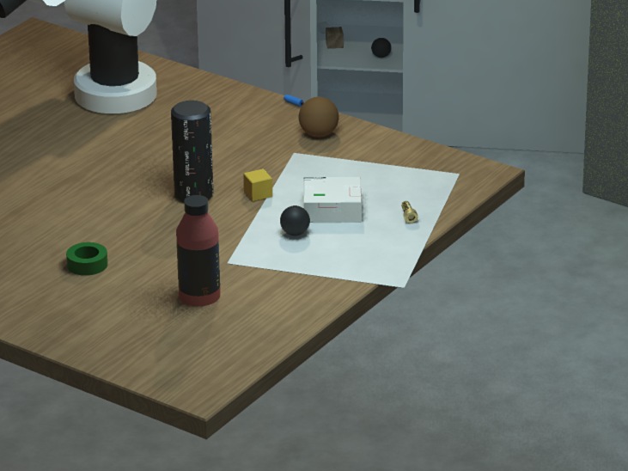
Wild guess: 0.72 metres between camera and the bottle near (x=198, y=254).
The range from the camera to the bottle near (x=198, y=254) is 3.36 metres.
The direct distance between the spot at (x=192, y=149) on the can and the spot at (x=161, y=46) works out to 2.16 metres.
